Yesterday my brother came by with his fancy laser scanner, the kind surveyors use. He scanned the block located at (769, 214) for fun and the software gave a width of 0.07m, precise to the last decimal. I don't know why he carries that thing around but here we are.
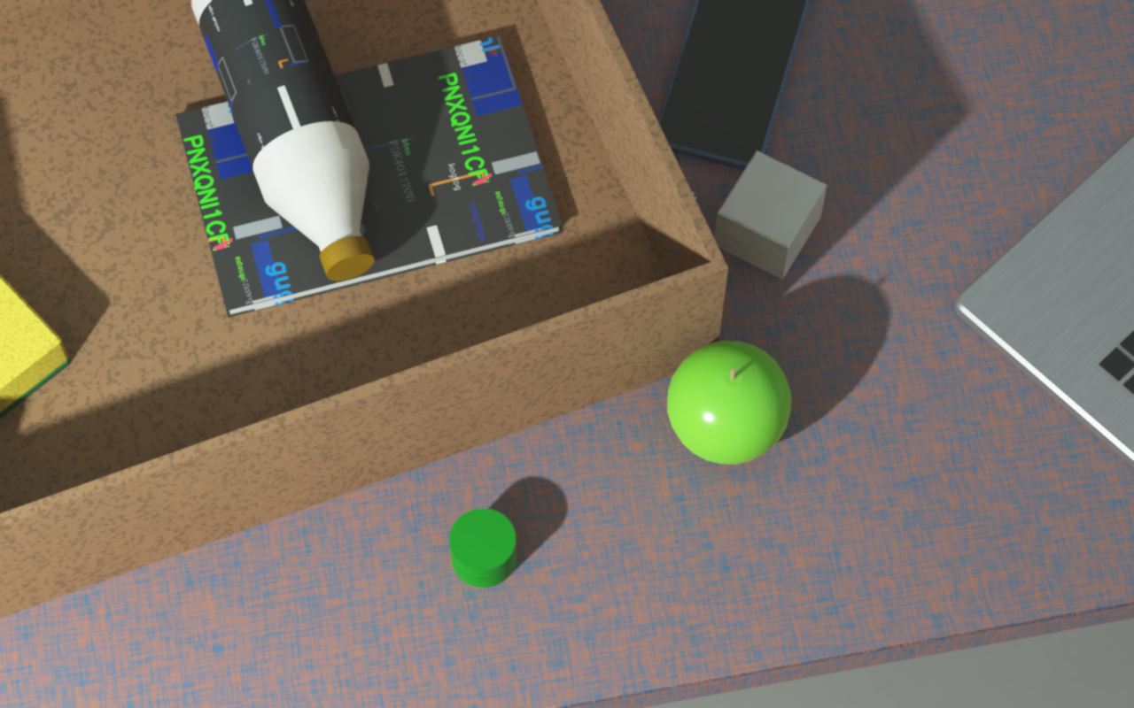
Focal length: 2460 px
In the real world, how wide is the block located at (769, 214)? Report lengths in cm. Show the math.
Physical size = 7.0 cm (from the question)
So the width is 7.0 cm.
